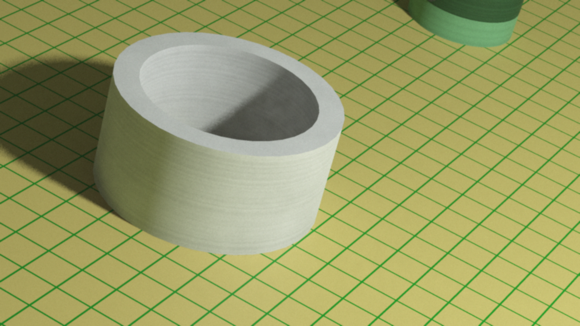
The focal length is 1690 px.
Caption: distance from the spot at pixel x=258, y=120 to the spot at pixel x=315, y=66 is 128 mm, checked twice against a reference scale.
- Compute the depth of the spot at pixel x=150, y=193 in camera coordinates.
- 832 mm.
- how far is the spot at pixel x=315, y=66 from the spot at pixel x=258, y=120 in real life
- 128 mm.
